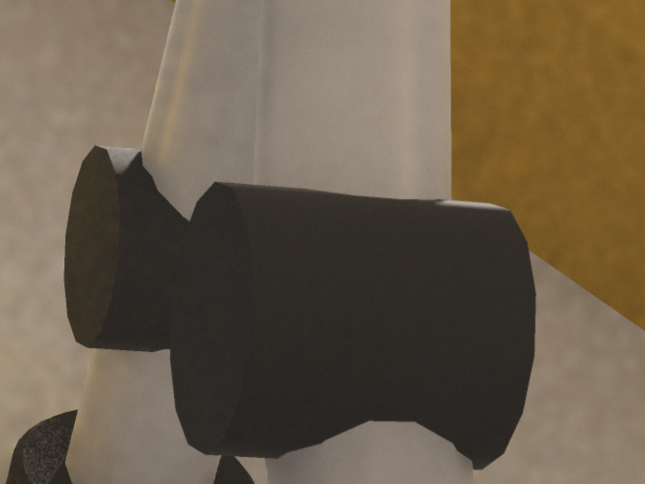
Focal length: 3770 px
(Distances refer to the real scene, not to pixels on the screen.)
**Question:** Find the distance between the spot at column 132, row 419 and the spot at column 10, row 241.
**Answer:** 28 centimeters.

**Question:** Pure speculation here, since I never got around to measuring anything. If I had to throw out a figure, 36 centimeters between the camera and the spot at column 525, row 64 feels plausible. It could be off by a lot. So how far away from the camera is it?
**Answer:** 191 centimeters.

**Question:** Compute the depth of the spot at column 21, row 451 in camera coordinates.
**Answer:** 162 centimeters.

